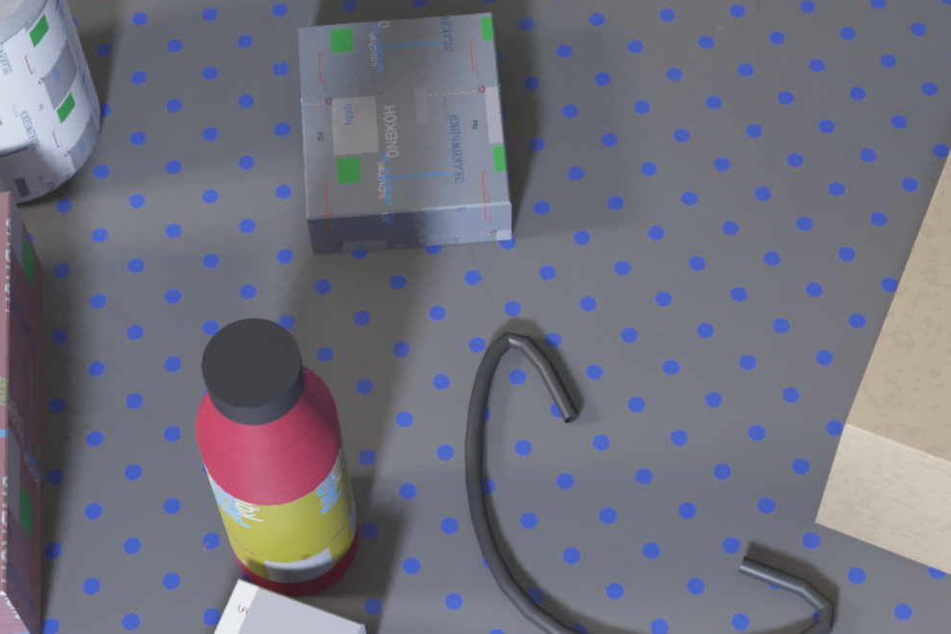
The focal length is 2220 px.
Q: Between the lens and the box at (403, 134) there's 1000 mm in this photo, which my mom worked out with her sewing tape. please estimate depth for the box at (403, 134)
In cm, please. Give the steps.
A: Distance ~ 100.0 cm (from the question)
There's nothing to calculate: the depth is 100.0 cm.
